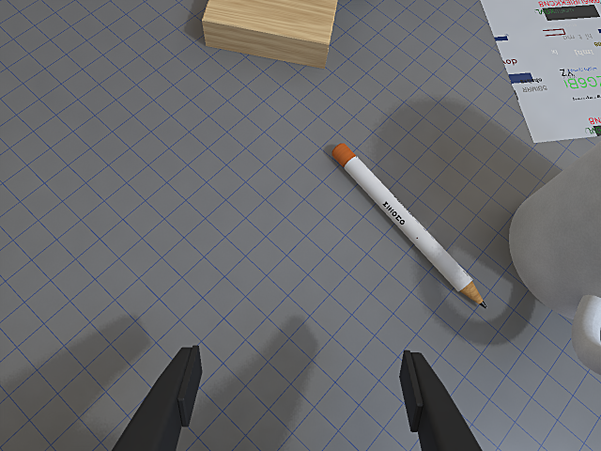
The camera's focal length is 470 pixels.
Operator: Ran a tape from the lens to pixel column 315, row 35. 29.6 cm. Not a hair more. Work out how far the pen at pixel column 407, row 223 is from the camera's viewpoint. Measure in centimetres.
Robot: That's 27 cm.
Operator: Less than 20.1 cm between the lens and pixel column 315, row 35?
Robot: nope
